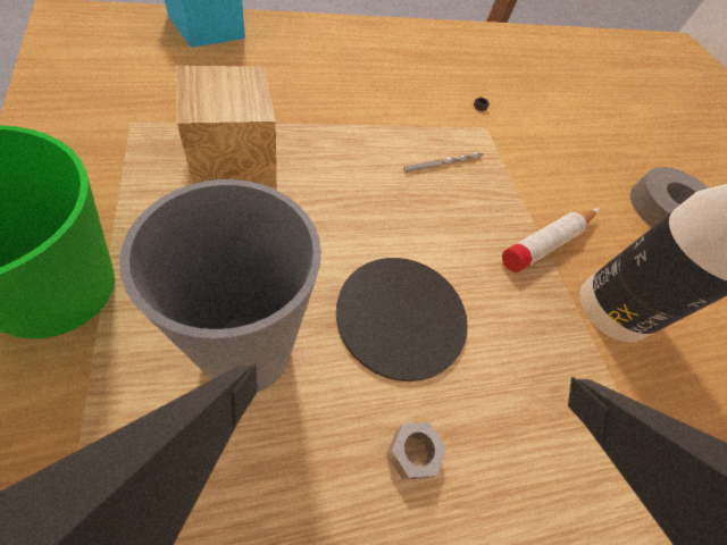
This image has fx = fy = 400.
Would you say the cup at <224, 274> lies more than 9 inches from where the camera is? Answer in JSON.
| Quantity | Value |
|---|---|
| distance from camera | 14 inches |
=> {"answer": true}
